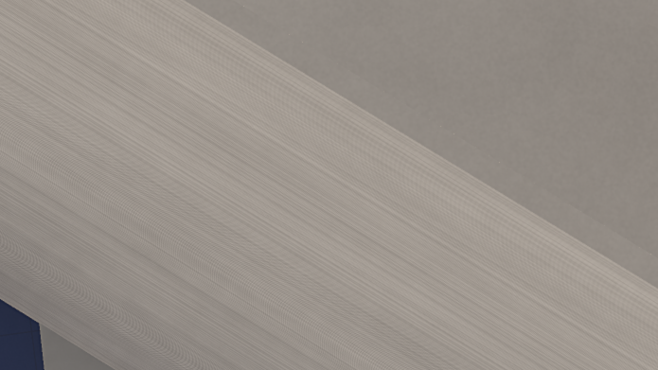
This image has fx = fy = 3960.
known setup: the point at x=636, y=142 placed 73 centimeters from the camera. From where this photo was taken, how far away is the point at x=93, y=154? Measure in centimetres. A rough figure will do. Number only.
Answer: 101
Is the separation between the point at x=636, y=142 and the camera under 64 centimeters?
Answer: no
